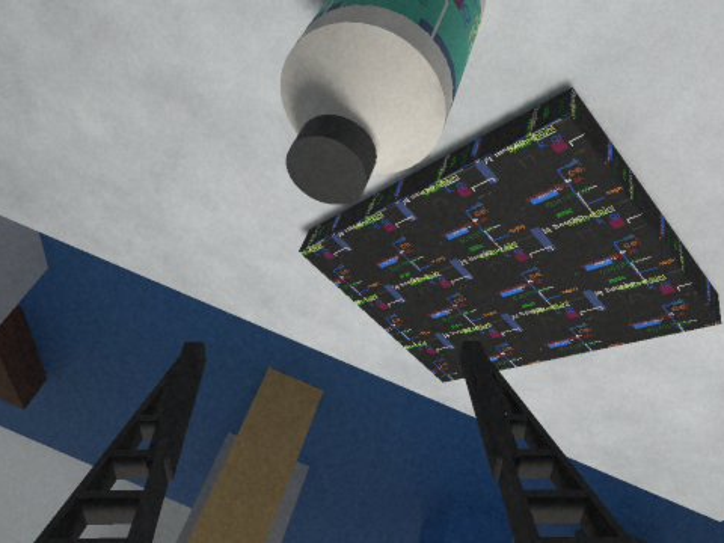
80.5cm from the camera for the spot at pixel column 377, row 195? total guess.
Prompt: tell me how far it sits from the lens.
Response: about 39.3cm

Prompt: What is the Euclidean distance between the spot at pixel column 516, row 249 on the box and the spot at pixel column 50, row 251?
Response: about 220.5cm

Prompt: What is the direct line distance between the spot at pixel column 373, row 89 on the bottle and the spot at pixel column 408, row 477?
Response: about 270.3cm

